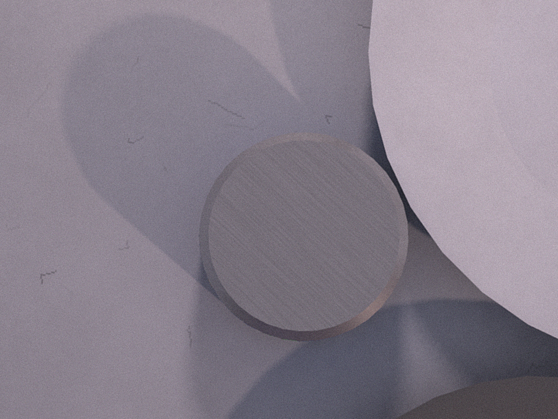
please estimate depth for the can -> 42.1 centimetres.
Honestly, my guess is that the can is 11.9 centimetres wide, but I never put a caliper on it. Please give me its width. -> 8.4 centimetres.
